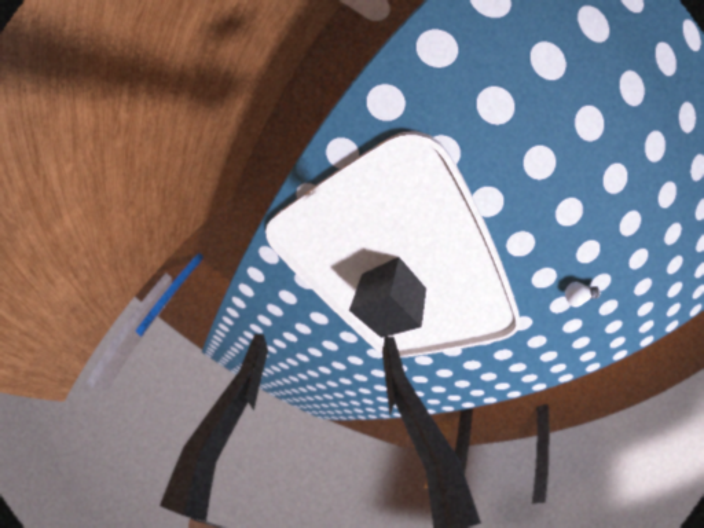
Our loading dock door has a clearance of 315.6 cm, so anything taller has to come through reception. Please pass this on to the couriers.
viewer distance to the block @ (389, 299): 22.5 cm
